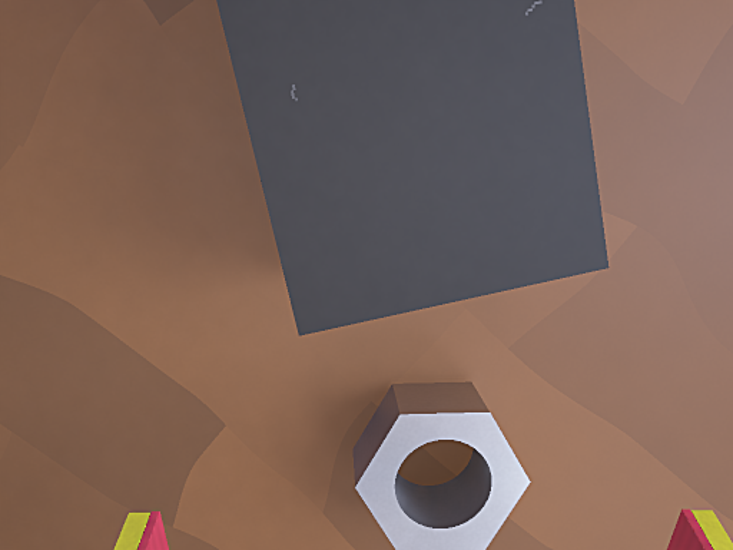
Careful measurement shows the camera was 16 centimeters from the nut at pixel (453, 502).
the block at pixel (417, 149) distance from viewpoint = 10 centimeters
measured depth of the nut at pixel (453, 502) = 16 centimeters
